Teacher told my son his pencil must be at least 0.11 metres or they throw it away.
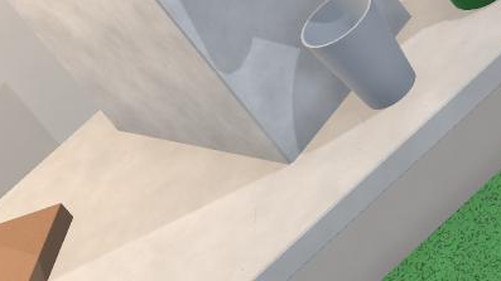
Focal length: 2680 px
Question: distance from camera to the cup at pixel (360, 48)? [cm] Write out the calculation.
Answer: Real span ≈ 12.6 cm
Edges: (322, 4), (408, 89)
Span in the image = √((408 - 322)² + (89 - 4)²) = 121 px
Depth = focal length · real span / span in the image = 2680 · 12.6 / 121 = 279.1 cm
